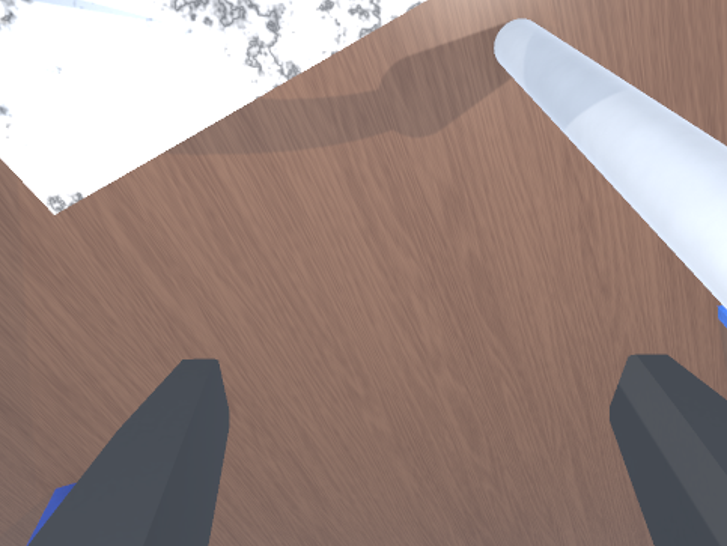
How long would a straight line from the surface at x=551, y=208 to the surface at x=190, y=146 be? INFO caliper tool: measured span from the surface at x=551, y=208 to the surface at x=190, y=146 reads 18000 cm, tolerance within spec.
18000 cm can't be right. It looks like about 77.4 cm.
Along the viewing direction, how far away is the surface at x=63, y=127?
27.9 cm.
